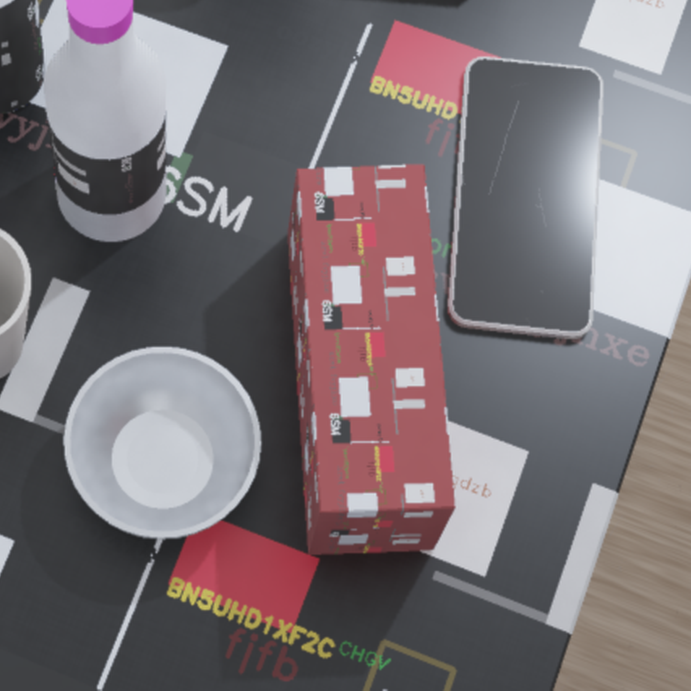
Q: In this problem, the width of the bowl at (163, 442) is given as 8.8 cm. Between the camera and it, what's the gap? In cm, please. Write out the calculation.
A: Real span = 8.8 cm (given)
Edge pixels: (65, 442), (260, 442)
Apparent span = 260 − 65 = 195 px
Focal length ≈ 2180 px
Depth = focal length × real span ÷ apparent span = 2180 × 8.8 ÷ 195 = 98.4 cm
